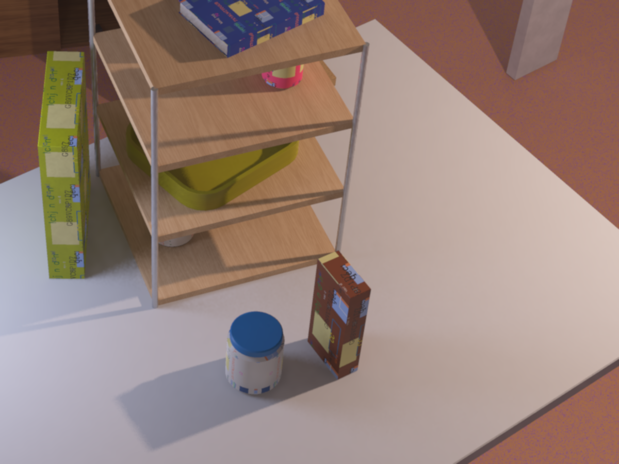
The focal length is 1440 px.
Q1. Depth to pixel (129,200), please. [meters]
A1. 2.44m.

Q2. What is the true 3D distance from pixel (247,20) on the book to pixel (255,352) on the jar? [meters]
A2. 0.49m.

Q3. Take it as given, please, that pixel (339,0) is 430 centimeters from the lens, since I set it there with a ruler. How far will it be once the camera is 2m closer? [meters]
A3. 2.3m.

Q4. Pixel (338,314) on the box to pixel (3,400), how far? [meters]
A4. 0.52m.

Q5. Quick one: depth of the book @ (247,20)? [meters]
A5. 2.04m.

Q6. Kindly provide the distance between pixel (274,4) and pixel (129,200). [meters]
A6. 0.53m.

